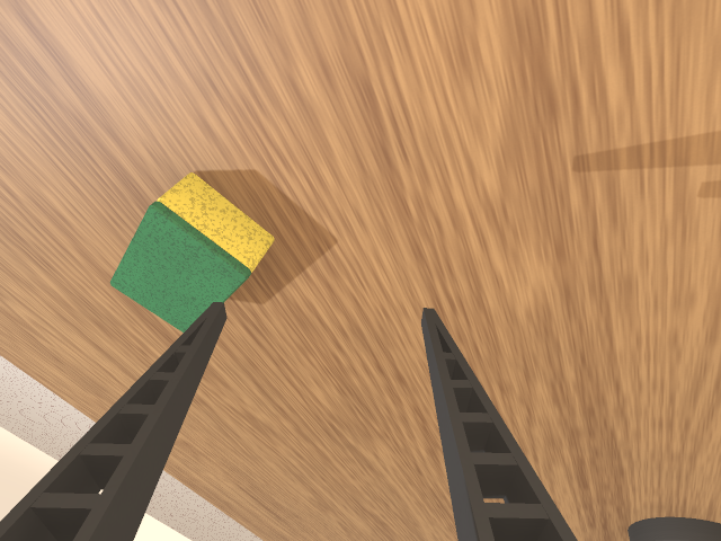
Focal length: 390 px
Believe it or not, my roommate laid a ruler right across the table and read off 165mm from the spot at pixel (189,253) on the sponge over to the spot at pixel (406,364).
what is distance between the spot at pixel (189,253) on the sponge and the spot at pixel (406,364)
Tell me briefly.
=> That's given as 165mm.
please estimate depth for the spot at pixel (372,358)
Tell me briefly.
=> Depth: 288mm.
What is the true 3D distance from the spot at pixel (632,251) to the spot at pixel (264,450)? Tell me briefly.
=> Straight line: 440mm.
